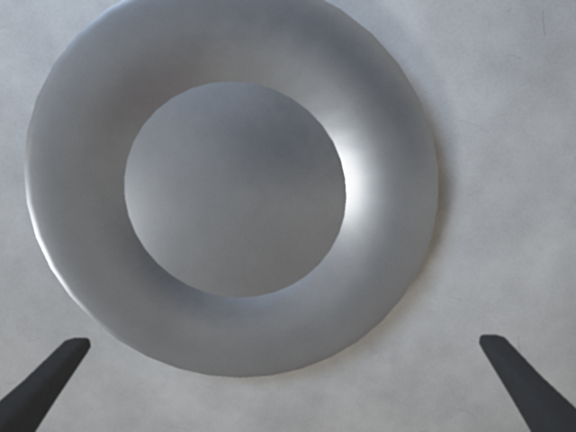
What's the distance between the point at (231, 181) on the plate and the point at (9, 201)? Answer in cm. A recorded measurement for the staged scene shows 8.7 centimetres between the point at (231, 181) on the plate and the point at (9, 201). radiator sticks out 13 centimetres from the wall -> 8.7
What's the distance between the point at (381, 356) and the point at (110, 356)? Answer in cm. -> 11.7
